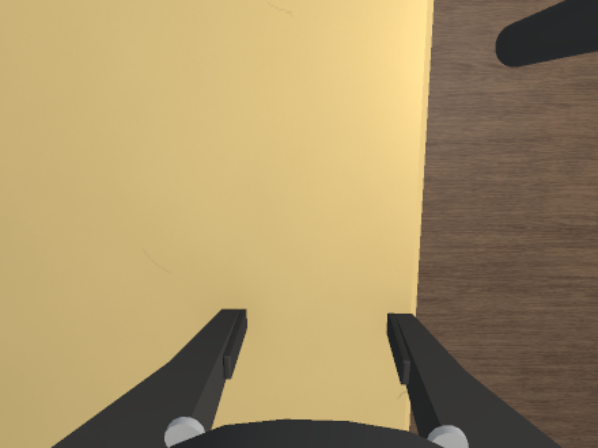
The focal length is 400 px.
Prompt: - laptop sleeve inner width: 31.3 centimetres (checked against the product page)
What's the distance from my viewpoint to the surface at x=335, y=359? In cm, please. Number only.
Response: 12.2

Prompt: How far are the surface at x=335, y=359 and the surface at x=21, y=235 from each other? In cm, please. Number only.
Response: 9.7

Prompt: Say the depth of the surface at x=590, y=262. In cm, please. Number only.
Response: 94.3

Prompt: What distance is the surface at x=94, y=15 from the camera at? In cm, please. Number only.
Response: 9.8

